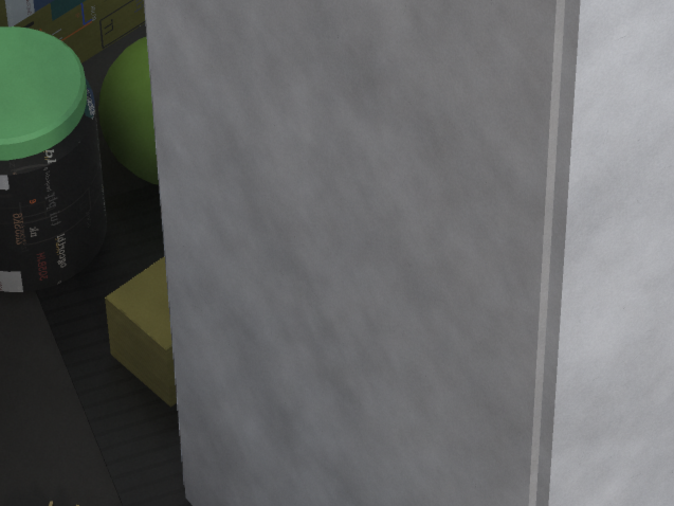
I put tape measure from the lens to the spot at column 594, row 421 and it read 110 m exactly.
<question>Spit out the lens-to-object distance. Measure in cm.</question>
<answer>About 114.4 centimeters, going by the photo. Is 110 m a typo?</answer>
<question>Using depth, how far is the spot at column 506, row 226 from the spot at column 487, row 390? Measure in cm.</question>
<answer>~9.7 centimeters</answer>
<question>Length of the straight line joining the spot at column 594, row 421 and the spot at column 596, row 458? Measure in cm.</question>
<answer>~2.4 centimeters</answer>
